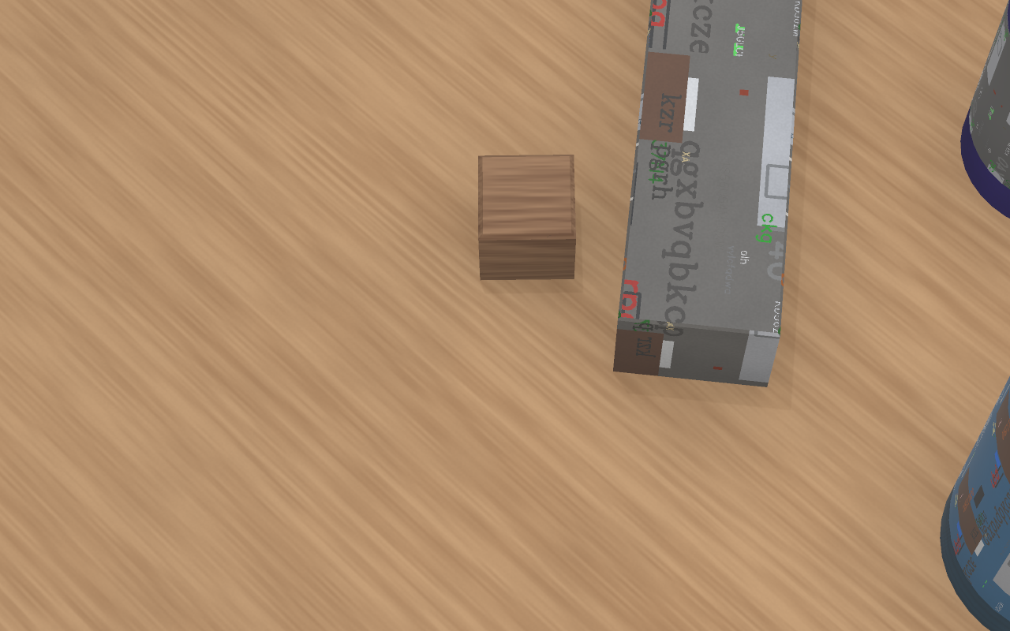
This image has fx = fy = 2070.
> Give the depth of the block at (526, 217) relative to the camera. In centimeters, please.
62.3 cm
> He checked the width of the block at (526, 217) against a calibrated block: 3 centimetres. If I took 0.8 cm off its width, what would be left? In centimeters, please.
2.2 cm
